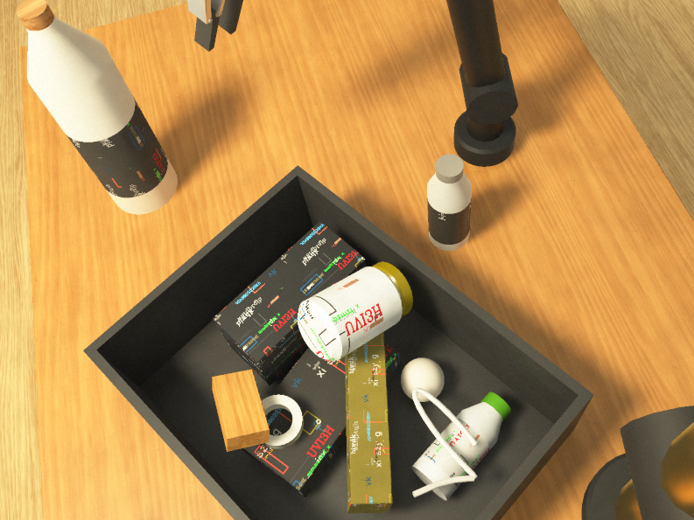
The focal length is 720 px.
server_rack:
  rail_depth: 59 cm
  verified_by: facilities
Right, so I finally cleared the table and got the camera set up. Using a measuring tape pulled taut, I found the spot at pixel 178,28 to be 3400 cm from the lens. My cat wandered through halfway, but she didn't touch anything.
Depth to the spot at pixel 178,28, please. It looks closer to 112.5 cm, so I'd double-check that 3400 cm.
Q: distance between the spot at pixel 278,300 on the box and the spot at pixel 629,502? ~38.9 cm
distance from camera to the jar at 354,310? I'd say 68.9 cm.
